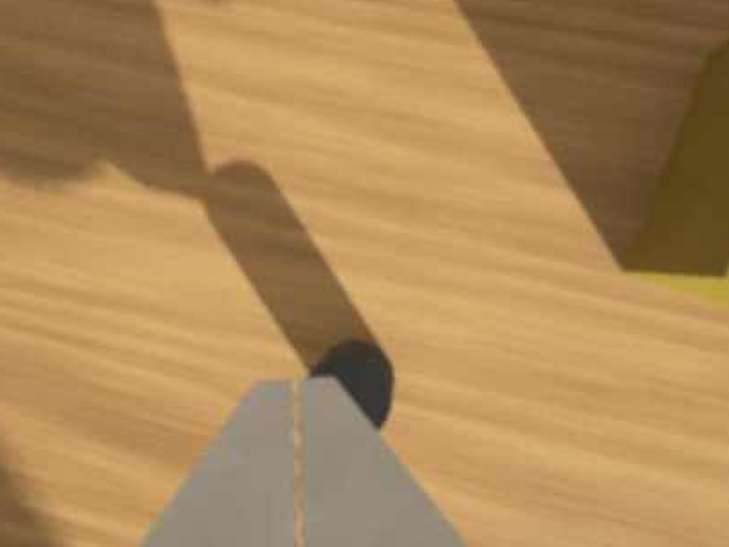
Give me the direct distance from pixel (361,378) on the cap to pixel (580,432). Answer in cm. 5.6 cm.
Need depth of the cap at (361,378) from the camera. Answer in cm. 13.5 cm.
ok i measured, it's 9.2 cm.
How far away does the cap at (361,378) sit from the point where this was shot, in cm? 9.2 cm.
